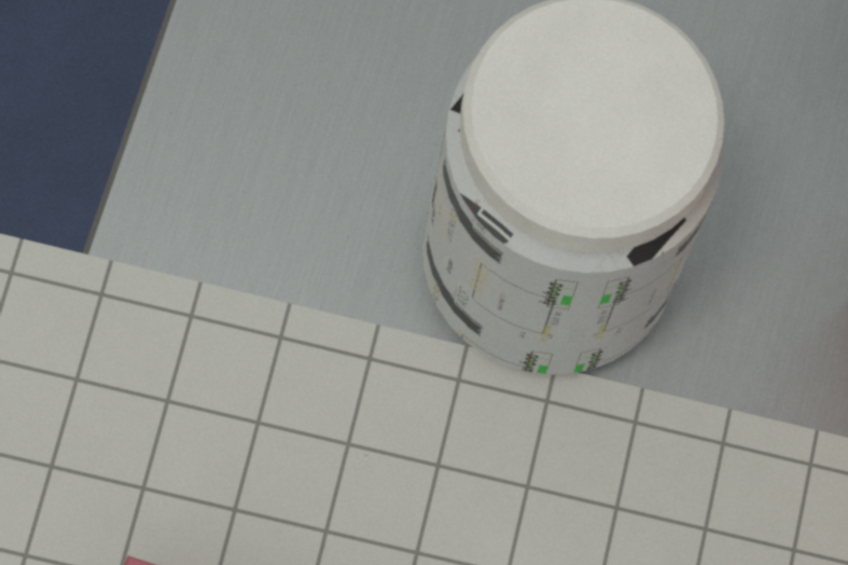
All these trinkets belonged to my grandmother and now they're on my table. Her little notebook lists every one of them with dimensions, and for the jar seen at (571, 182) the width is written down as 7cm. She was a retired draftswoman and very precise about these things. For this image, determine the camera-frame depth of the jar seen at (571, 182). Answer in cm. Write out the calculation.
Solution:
True size = 7.0 cm (given)
Edges: (442, 145), (701, 224)
Size in pixels = sqrt((701 - 442)^2 + (224 - 145)^2) = 271 px
Focal length: about 3140 px
Depth = focal length * true size / size in pixels = 3140 * 7.0 / 271 = 81.1 cm
